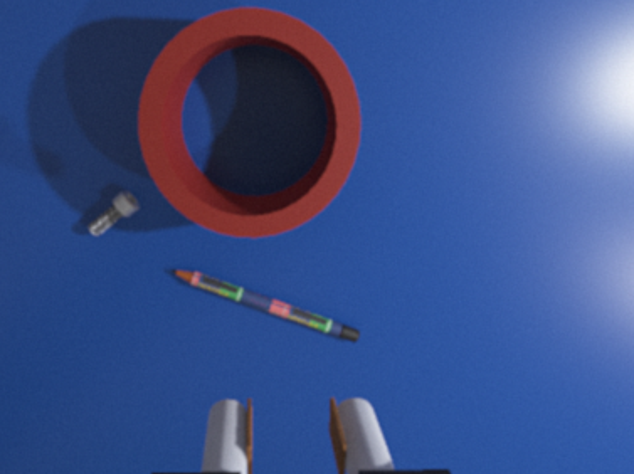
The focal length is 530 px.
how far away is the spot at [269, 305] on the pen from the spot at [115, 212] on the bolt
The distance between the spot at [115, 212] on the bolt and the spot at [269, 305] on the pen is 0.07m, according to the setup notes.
0.07m
